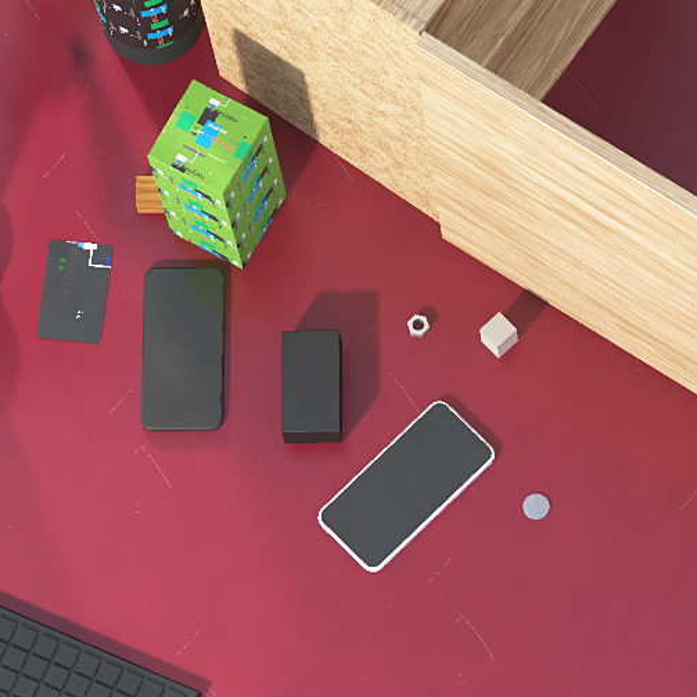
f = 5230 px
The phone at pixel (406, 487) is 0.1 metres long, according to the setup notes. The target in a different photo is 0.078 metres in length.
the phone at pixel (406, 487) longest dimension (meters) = 0.1
